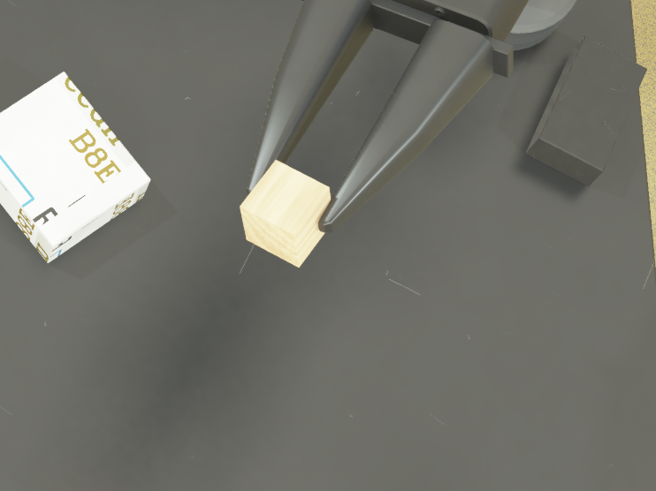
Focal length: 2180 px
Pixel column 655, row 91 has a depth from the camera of 2.39 metres.
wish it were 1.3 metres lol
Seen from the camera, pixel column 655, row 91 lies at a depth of 2.39 metres.
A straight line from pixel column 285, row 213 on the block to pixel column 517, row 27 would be 0.442 metres long.
